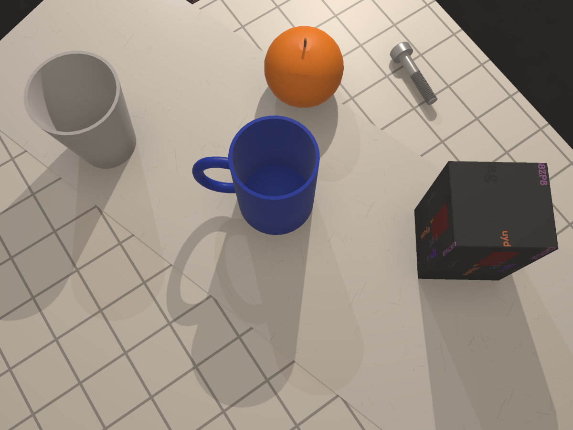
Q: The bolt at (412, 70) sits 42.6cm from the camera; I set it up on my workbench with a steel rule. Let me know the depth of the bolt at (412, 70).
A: 42.6cm
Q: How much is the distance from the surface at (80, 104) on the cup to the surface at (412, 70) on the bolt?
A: 24.8cm
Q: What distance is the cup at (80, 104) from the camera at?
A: 39.9cm
